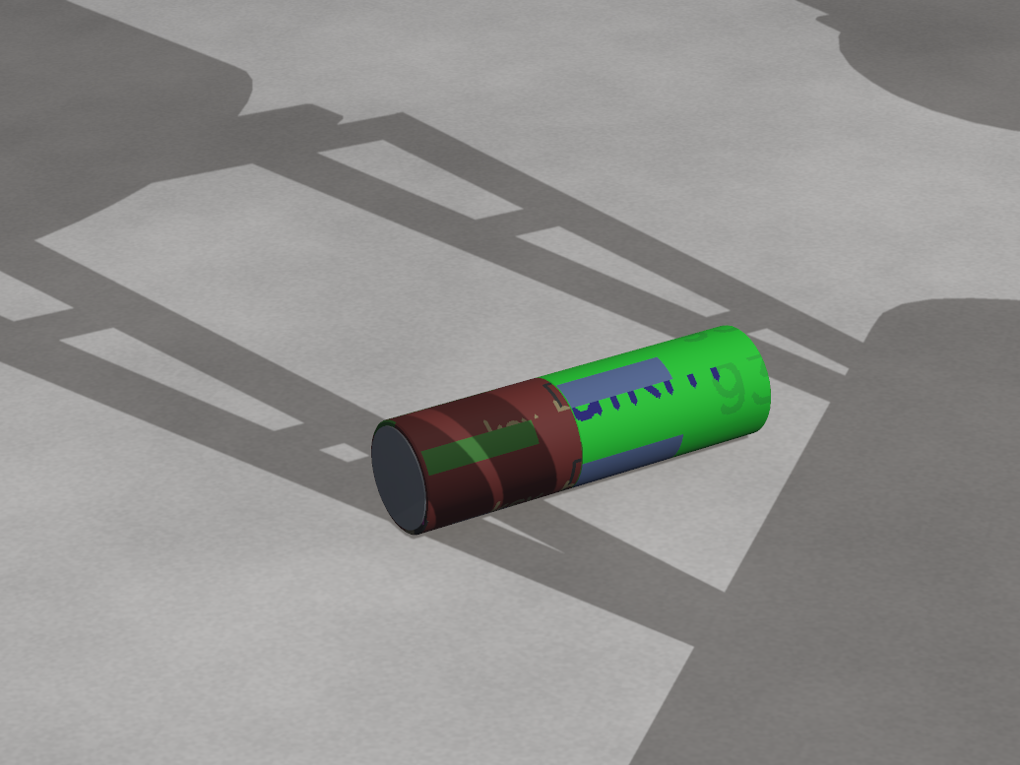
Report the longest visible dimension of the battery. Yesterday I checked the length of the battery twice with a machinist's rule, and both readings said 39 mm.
39 mm.
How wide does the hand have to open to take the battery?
11 mm.
